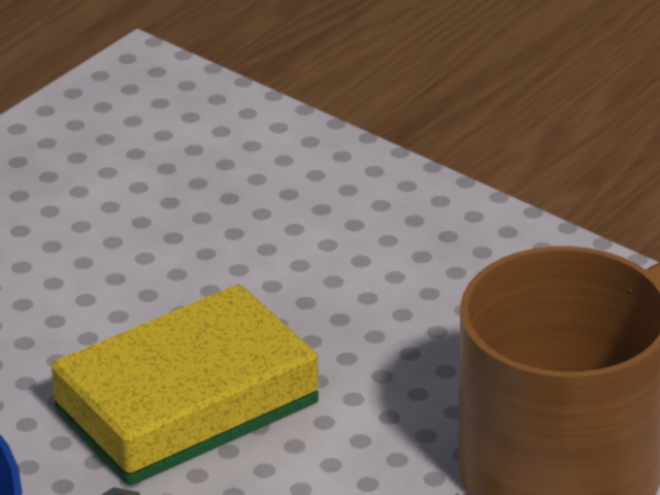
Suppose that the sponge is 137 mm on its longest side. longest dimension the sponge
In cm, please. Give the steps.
True size = 13.7 cm (given)
There's nothing to calculate: the length is 13.7 cm.
